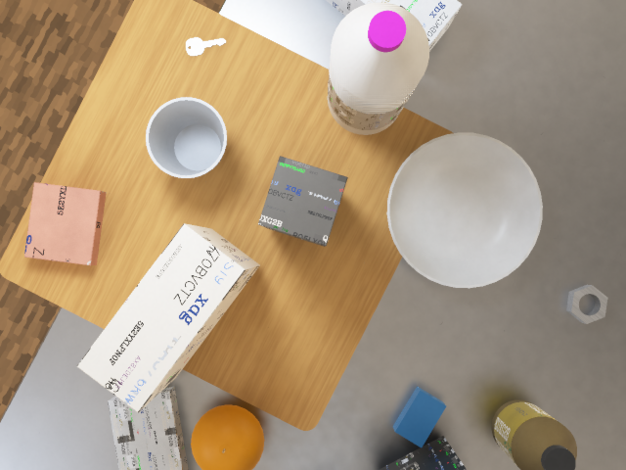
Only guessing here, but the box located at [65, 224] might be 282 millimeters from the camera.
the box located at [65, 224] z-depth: 973 millimeters
